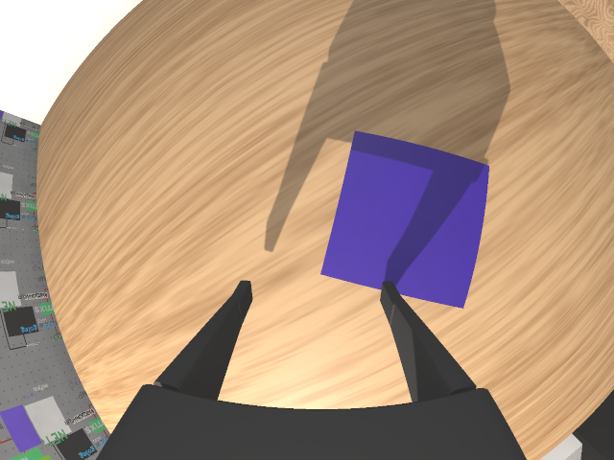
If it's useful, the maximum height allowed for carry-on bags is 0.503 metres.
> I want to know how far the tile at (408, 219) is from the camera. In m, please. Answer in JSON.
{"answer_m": 0.165}
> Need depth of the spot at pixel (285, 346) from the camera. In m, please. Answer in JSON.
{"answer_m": 0.182}
